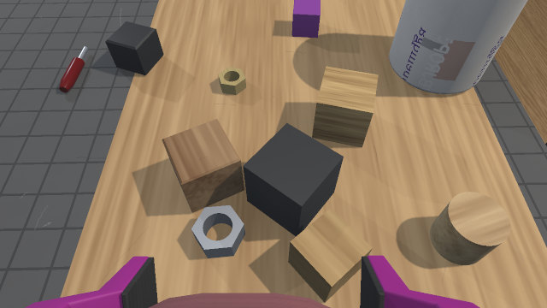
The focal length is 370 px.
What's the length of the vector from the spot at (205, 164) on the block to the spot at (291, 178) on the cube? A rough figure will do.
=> ~5 centimetres
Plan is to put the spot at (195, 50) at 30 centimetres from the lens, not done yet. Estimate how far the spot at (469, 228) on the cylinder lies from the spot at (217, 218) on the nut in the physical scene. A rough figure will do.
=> ~14 centimetres
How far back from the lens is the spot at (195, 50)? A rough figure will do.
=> ~32 centimetres
